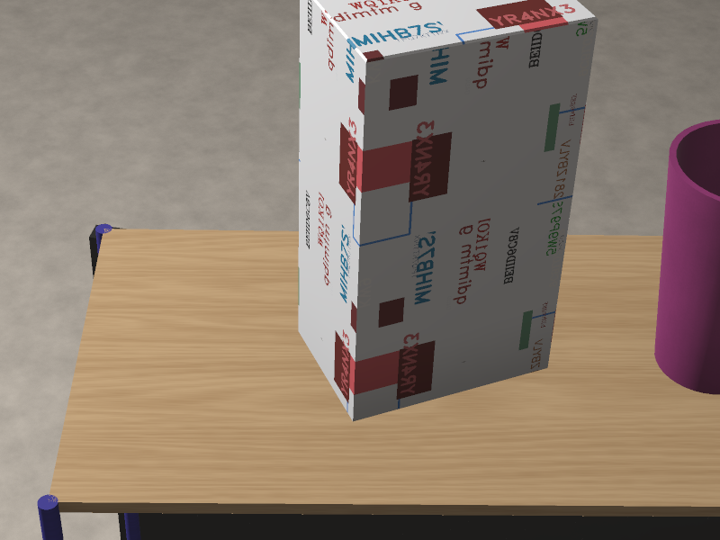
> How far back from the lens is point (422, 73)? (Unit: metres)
0.535 m
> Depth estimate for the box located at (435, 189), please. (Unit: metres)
0.571 m
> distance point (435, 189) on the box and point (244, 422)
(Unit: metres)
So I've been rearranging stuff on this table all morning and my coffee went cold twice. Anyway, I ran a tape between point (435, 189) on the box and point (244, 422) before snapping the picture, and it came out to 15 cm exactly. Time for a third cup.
0.15 m
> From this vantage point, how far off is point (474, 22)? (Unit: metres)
0.589 m
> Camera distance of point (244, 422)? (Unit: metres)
0.679 m
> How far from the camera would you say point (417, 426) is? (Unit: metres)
0.68 m
